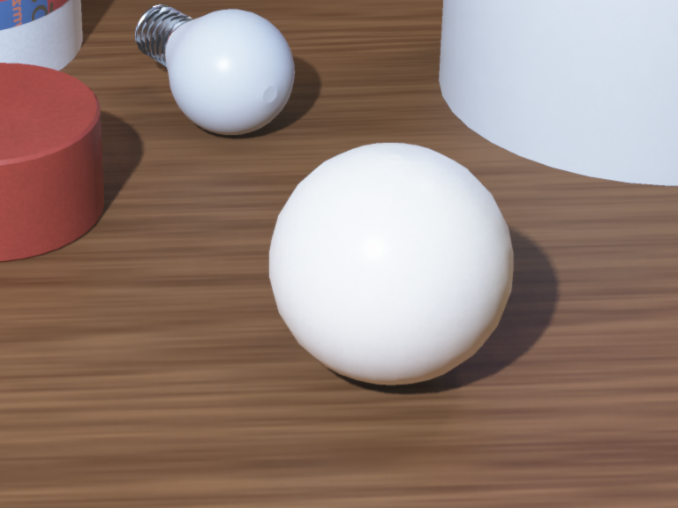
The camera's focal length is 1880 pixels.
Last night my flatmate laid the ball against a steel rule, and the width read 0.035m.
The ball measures 0.035m across.
